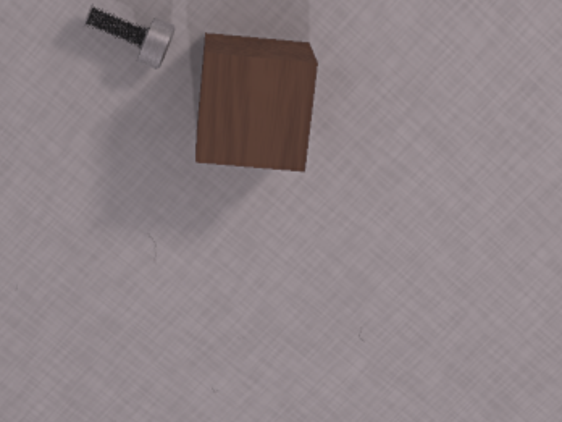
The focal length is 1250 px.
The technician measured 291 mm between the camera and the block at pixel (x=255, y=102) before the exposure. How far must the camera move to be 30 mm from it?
That comes to 261 mm.

